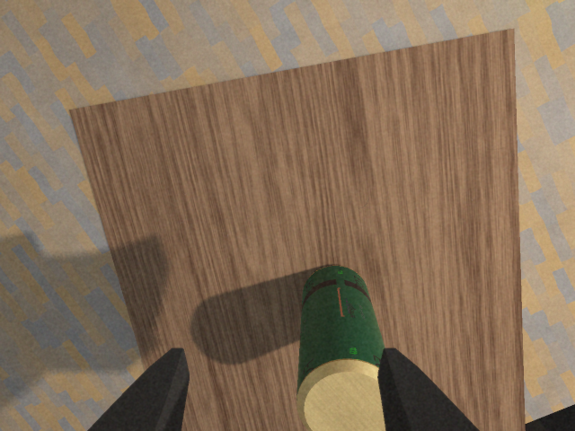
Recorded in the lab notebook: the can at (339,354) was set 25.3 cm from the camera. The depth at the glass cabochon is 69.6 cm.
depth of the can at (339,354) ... 25.3 cm
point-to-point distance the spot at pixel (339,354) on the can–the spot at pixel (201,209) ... 20.3 cm
